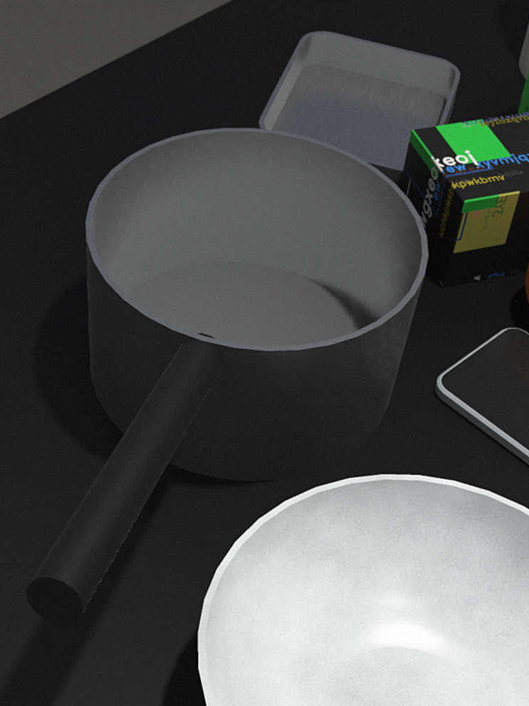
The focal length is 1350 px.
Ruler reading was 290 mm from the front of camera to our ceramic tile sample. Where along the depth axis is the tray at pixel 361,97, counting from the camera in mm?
~923 mm
